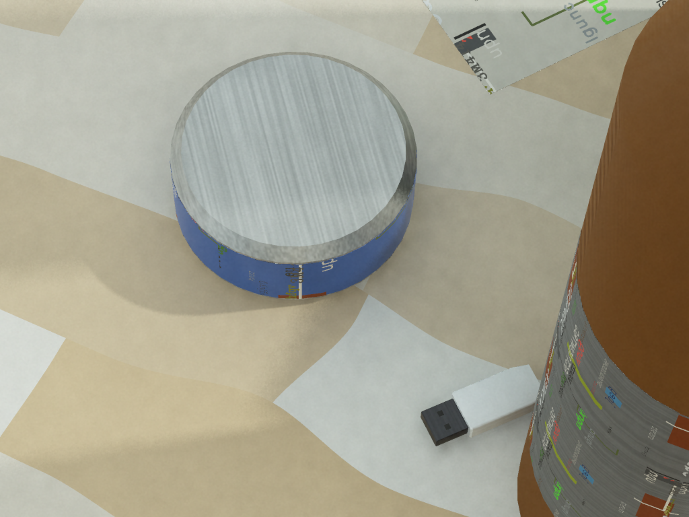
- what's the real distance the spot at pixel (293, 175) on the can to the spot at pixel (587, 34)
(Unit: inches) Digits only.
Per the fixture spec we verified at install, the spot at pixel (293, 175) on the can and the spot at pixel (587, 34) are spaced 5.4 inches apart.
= 5.4
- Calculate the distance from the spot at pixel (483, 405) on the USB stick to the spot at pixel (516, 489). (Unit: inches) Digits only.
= 1.1
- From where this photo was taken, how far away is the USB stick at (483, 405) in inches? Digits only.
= 24.4
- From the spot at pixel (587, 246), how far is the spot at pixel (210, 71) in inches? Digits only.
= 10
